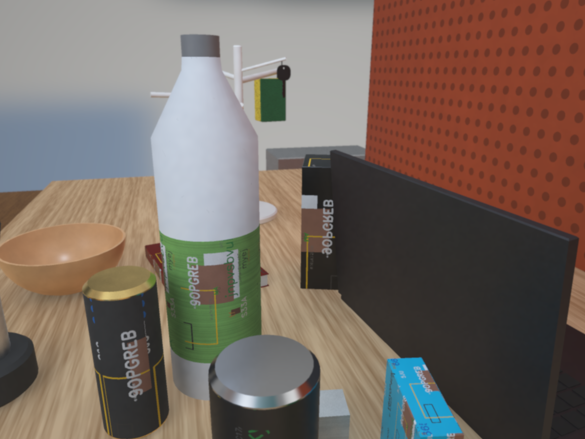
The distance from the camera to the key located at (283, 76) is 81.6 centimeters.
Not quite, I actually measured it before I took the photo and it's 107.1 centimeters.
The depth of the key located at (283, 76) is 107.1 centimeters.
